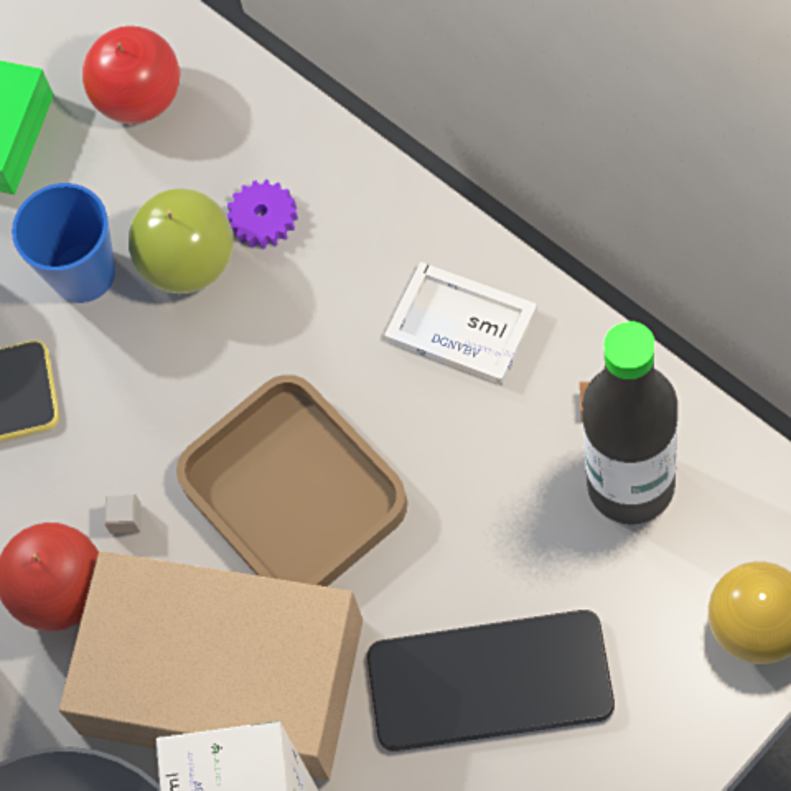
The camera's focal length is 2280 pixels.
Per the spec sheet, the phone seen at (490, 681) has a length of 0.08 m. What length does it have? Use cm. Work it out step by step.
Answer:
Physical size = 8.0 cm (as stated)
There's nothing to calculate: the length is 8.0 cm.
